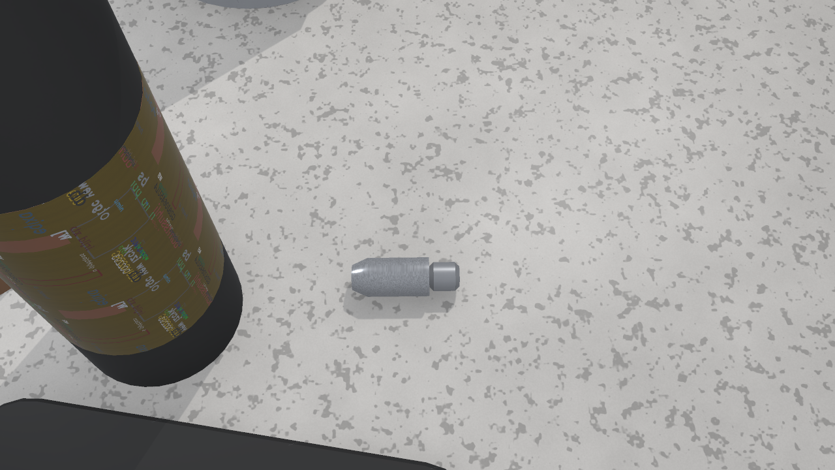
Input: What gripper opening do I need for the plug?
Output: It measures about 18 mm.
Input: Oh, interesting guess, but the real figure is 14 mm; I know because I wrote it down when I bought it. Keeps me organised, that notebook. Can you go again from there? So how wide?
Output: I'll go with the given 14 mm.
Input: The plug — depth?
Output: 284 mm.
